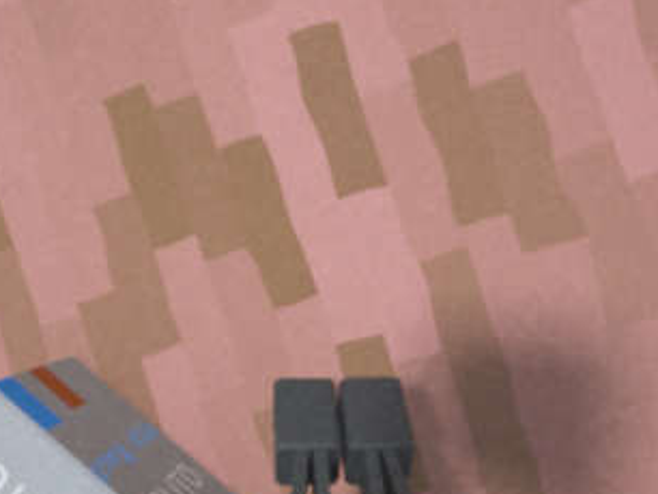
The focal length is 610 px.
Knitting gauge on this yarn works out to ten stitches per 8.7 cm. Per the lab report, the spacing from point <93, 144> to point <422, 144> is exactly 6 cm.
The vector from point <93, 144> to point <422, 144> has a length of 6 cm.
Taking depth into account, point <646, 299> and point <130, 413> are 9 cm apart.
